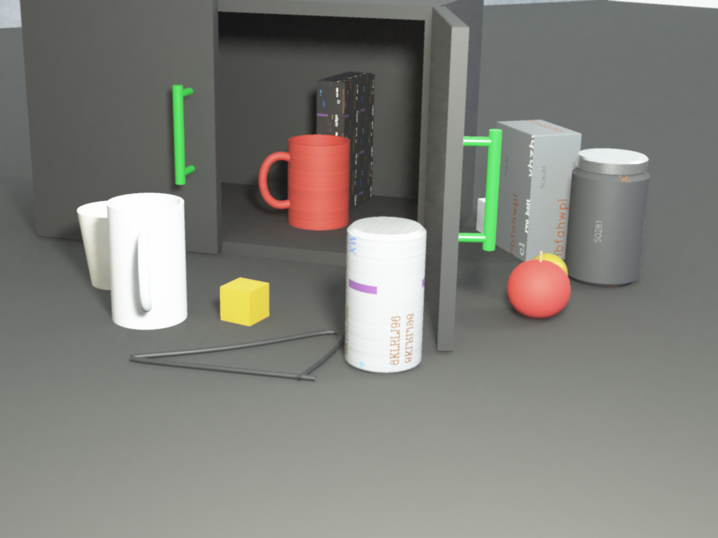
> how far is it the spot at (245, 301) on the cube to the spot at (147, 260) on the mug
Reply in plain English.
From the spot at (245, 301) on the cube to the spot at (147, 260) on the mug it is 10.7 cm.
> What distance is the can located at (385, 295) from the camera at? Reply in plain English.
Measured from the camera, the can located at (385, 295) is 88.1 cm away.
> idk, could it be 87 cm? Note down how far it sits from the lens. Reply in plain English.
In camera coordinates, the can located at (385, 295) has a depth of 88.1 cm.
